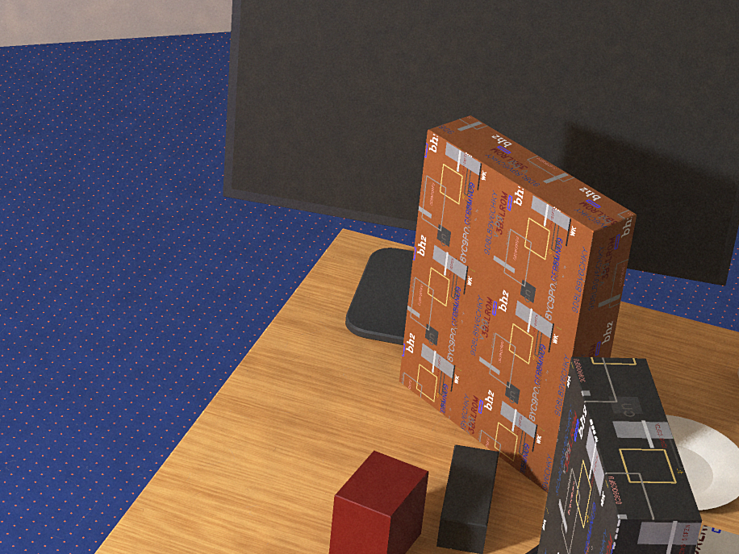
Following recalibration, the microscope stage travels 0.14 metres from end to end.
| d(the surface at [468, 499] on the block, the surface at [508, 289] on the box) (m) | 0.19 |
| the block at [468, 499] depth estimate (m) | 1.73 |
